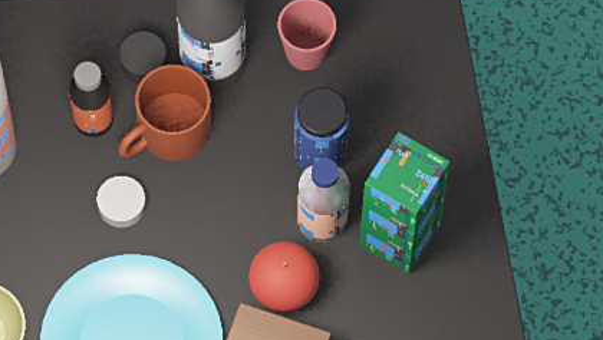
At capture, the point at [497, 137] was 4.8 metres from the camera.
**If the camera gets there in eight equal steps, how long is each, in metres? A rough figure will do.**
0.6 metres

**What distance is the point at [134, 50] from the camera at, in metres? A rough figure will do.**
3.9 metres

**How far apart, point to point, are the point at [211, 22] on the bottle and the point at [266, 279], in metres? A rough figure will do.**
0.3 metres

